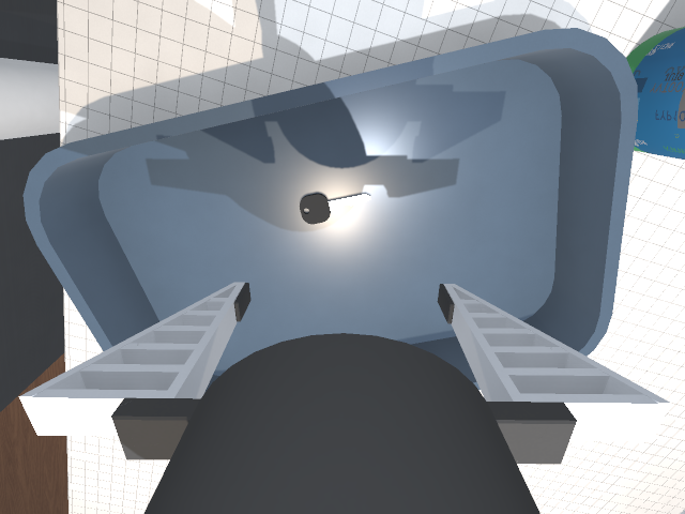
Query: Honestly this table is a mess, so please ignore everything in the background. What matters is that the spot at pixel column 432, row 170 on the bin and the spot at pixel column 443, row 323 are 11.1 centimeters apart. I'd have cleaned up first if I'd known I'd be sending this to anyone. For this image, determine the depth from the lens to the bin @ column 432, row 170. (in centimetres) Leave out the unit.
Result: 20.7
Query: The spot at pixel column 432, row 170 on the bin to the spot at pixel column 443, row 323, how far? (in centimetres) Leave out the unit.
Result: 11.1
